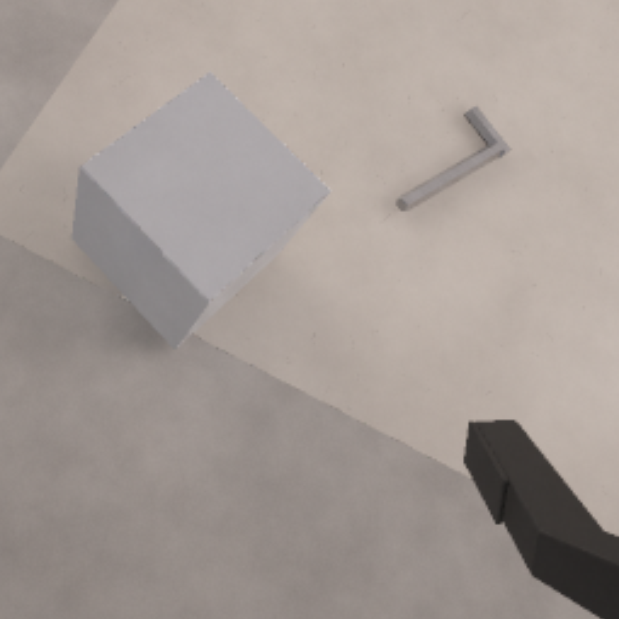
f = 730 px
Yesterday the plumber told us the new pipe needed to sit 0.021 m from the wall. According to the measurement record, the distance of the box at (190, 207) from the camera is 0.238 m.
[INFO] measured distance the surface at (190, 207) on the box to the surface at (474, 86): 0.207 m
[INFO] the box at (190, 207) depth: 0.238 m
